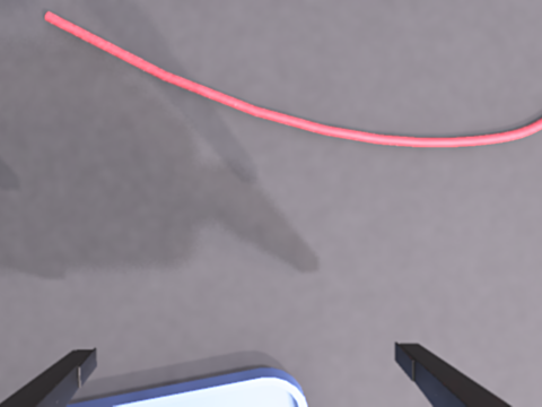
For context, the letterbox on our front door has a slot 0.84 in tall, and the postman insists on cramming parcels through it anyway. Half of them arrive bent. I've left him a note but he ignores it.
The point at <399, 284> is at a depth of 10 in.
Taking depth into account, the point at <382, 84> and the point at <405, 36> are 1 in apart.
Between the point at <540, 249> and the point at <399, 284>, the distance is 3 in.
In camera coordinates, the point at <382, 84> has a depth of 9 in.
